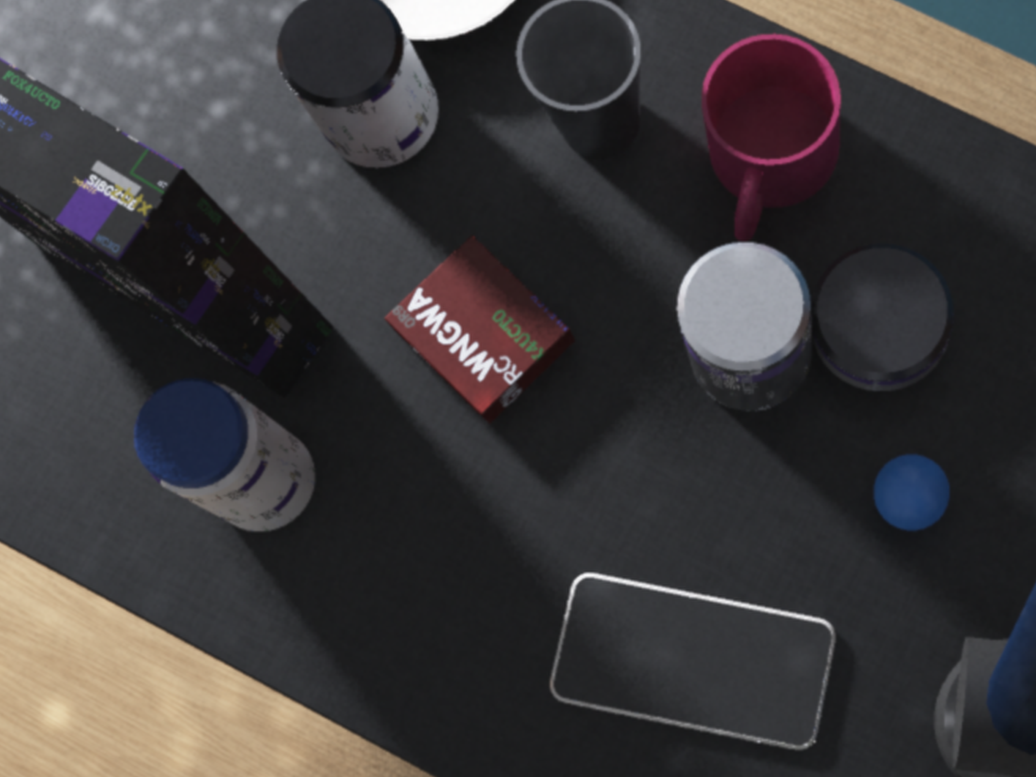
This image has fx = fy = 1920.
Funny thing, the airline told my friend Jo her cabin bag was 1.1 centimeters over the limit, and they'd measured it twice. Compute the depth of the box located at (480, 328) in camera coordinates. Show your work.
Actual size: about 9.0 cm
Endpoints: (429, 277), (533, 381)
Size in pixels = sqrt((533 - 429)^2 + (381 - 277)^2) = 147 px
Depth = focal length * actual size / size in pixels = 1920 * 9.0 / 147 = 117.6 cm
